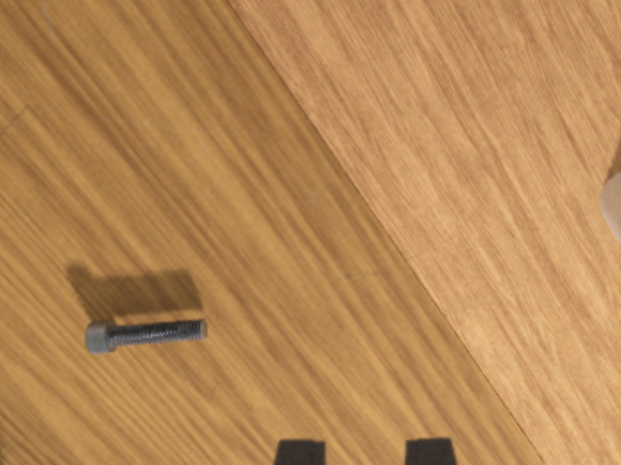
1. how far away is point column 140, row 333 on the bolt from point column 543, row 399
About 104.1 cm.
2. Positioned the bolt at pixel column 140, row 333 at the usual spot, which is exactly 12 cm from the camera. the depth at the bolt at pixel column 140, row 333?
It's 12 cm.
